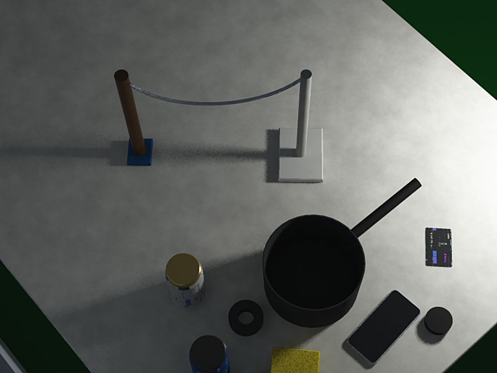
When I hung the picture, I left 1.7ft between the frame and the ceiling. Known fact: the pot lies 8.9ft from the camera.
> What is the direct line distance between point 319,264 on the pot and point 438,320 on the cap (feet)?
1.2ft.
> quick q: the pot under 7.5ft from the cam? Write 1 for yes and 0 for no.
0
